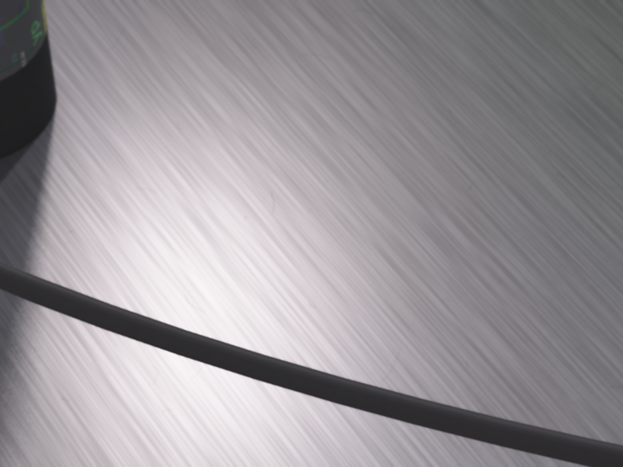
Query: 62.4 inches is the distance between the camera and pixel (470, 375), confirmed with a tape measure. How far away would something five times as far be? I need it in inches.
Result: Going by the figure you gave, it's 312 inches.
